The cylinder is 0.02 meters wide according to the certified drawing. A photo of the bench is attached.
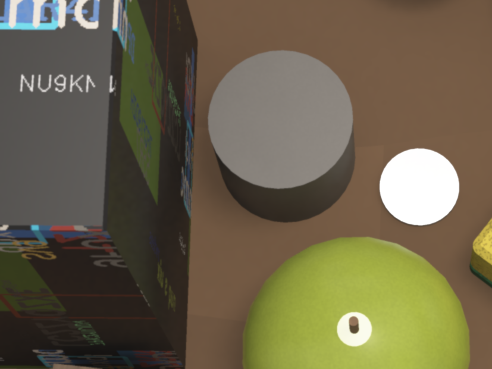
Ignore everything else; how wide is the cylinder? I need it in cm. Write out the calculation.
Physical size ≈ 2.0 cm (from the question)
So the width is 2.0 cm.
